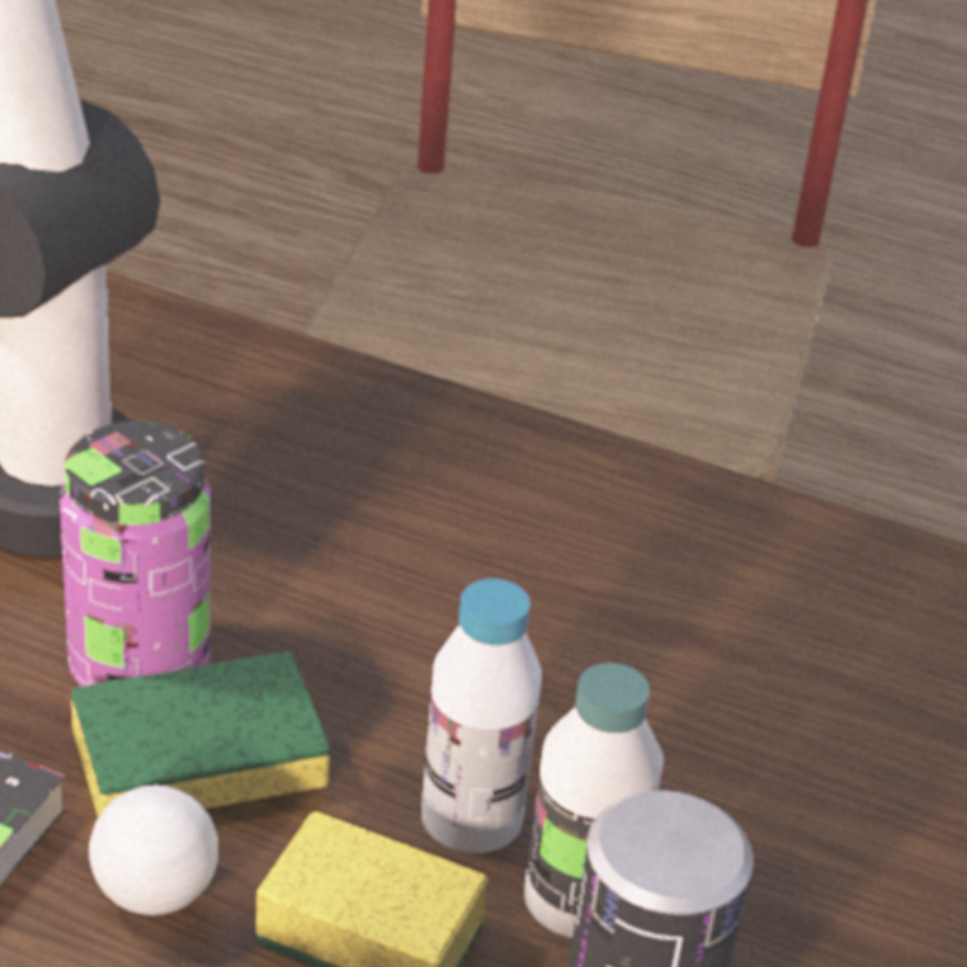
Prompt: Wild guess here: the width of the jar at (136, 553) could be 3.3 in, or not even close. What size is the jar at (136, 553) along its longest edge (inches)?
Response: approximately 4.8 in

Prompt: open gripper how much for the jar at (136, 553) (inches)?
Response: approximately 2.7 in

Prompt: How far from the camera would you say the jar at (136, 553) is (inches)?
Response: approximately 40.7 in

